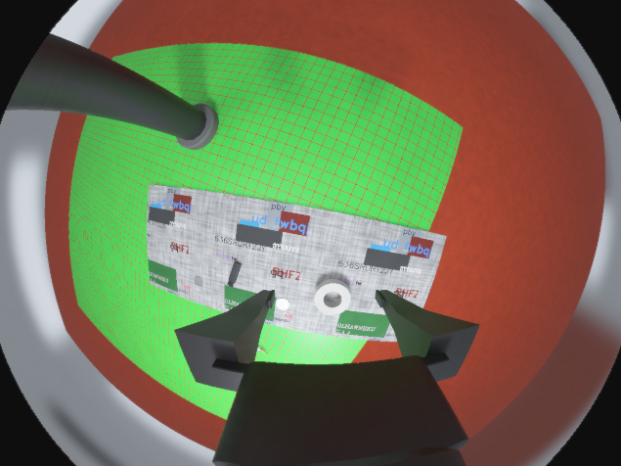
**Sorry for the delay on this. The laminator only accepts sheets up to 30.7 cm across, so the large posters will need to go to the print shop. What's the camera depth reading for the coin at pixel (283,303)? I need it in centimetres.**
36.2 cm

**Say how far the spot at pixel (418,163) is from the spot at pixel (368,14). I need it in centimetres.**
150.1 cm

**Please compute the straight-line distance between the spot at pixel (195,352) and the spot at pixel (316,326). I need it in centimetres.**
33.1 cm

